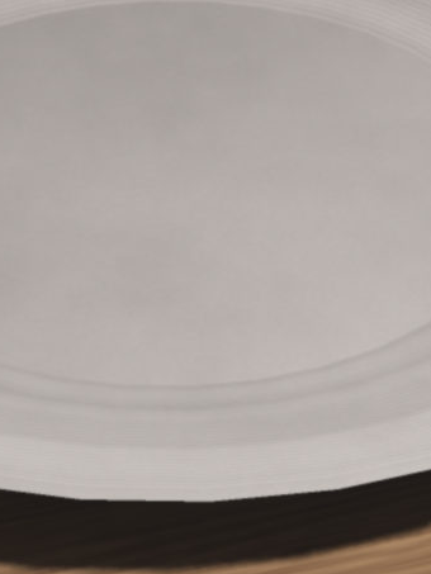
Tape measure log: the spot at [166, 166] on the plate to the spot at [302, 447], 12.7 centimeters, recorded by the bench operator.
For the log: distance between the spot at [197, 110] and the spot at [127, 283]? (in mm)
74 mm

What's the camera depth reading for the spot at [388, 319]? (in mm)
662 mm

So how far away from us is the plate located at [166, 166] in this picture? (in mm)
712 mm

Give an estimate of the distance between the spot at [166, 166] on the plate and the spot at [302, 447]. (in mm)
127 mm

